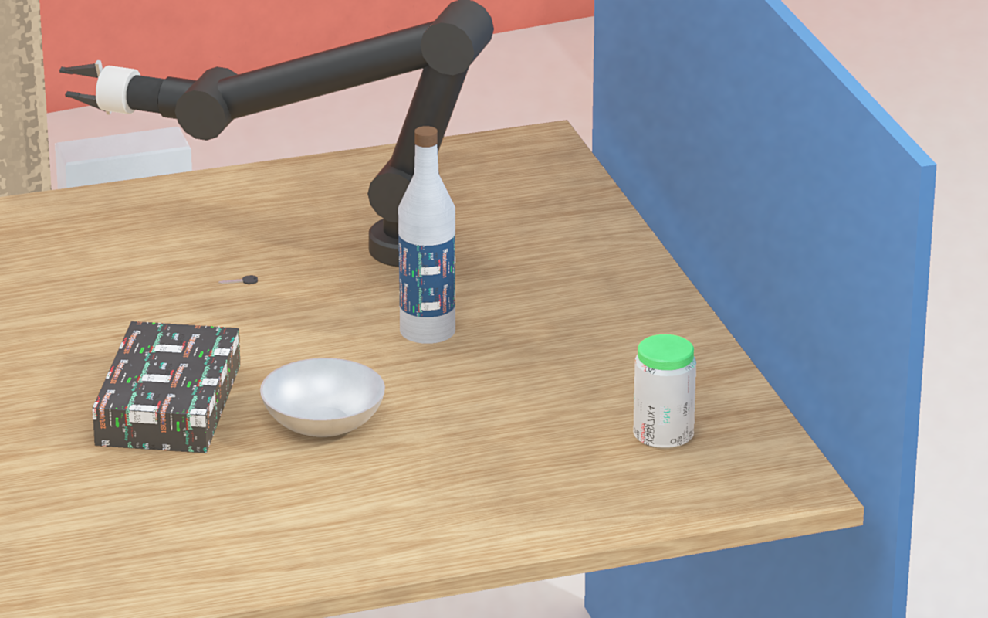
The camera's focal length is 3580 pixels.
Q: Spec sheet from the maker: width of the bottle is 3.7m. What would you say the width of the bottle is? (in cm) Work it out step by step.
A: 3.7m can't be right, so I'll go by the picture.
Distance ≈ 479.8 cm
Endpoints: (398, 234), (455, 234)
Apparent size = 455 - 398 = 57 px
Actual size = distance × apparent size / focal length = 479.8 × 57 / 3580 = 7.6 cm
